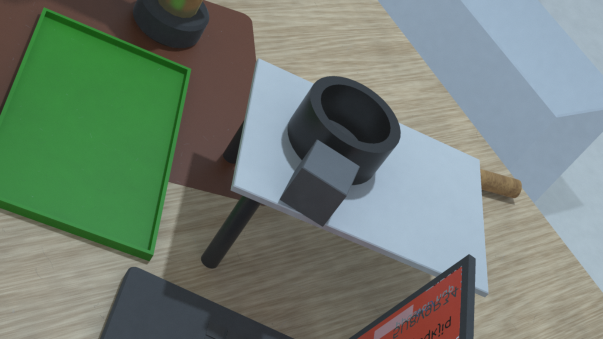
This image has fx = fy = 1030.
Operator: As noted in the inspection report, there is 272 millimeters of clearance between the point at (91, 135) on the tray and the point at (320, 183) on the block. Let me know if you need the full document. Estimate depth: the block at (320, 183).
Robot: approx. 899 millimeters
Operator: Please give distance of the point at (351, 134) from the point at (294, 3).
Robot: approx. 396 millimeters
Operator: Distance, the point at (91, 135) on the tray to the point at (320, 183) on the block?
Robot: 272 millimeters
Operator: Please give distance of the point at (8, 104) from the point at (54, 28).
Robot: approx. 148 millimeters
